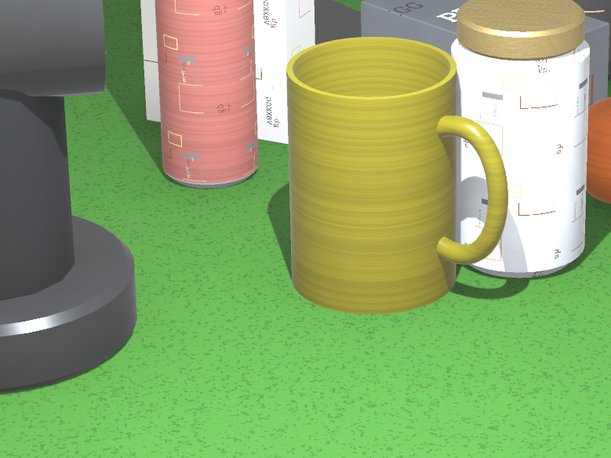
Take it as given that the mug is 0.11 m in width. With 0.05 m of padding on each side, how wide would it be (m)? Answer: 0.21 m
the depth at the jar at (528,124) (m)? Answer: 1.25 m
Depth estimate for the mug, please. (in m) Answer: 1.23 m
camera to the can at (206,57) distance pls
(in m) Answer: 1.36 m
